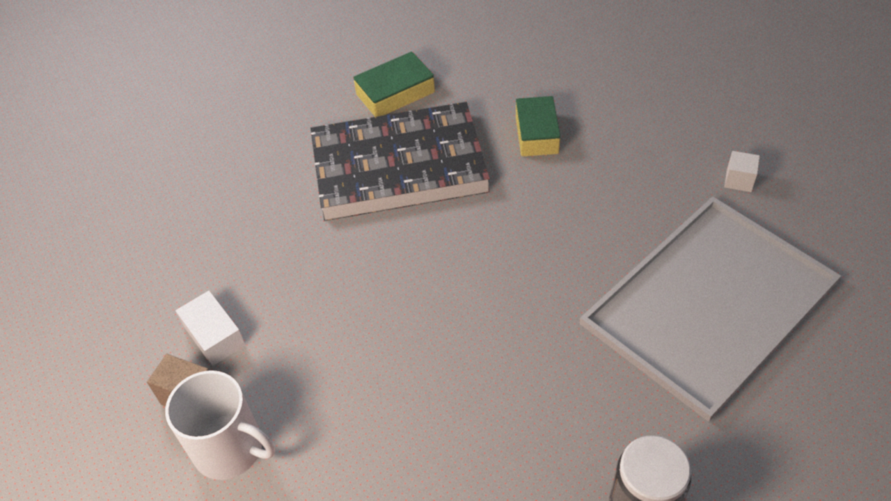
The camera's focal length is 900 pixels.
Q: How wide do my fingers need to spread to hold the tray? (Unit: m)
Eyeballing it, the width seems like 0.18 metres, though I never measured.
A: Somewhere near 0.211 metres.
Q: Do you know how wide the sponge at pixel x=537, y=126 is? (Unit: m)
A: Roughly 0.061 metres.
